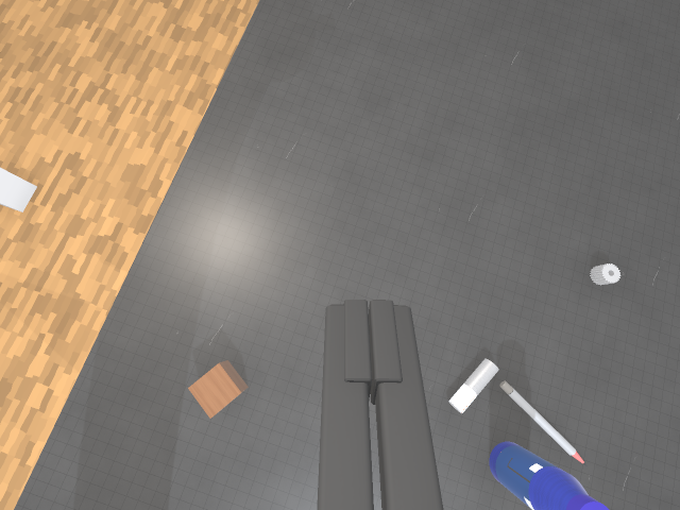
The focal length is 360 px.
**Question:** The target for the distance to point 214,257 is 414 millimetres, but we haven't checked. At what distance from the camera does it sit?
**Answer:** 430 millimetres.

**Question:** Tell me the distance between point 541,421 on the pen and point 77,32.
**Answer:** 1932 millimetres.

